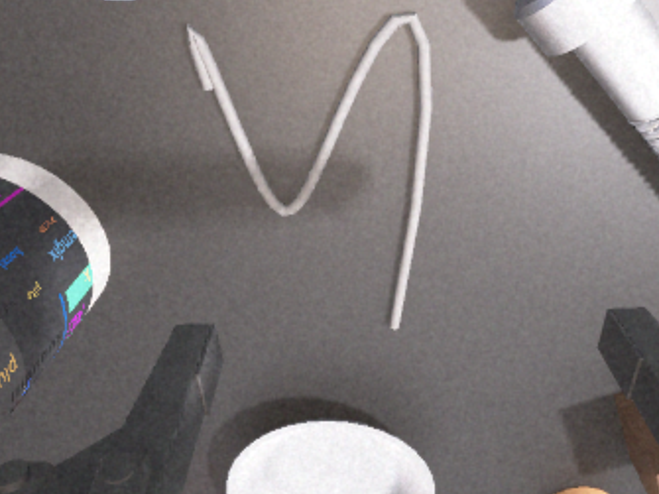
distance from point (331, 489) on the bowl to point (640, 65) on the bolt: 8.4 inches
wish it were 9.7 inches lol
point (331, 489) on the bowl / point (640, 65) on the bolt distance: 8.4 inches
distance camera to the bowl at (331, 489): 10.3 inches
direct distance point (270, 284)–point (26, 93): 3.9 inches
